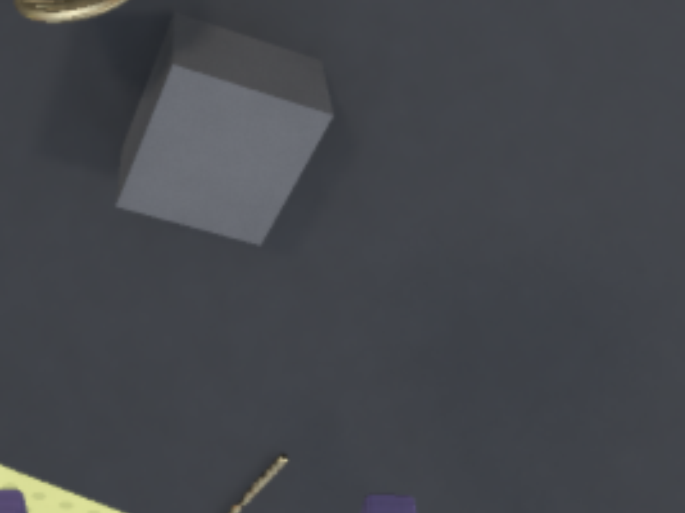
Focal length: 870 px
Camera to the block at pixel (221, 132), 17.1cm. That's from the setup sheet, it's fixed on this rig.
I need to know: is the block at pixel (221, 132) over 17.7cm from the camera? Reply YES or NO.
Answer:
NO
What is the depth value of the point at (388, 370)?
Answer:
26.3cm
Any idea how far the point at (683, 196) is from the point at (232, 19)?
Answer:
12.3cm
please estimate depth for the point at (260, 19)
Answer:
17.8cm
